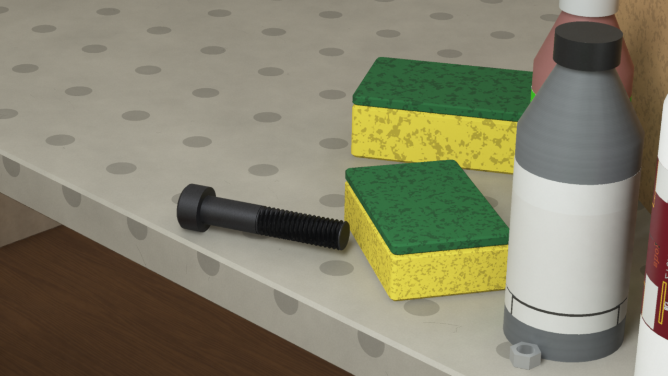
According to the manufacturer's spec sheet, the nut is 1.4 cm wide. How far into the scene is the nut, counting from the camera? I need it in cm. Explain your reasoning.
Actual span = 1.4 cm (as stated)
Edges: (510, 354), (540, 357)
Span in the image = sqrt((540 - 510)**2 + (357 - 354)**2) = 30 px
Focal length ~ 1630 px
Depth = focal length * actual span / span in the image = 1630 * 1.4 / 30 = 76.1 cm
